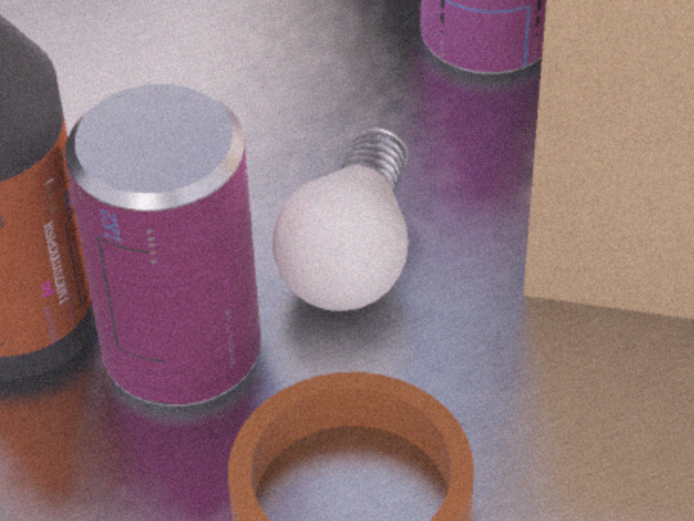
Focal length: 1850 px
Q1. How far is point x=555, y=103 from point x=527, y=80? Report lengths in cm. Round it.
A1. about 18 centimeters

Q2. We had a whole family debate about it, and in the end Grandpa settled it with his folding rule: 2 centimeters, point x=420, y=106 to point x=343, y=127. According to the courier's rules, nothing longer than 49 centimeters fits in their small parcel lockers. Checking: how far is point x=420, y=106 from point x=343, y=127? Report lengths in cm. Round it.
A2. 2 centimeters

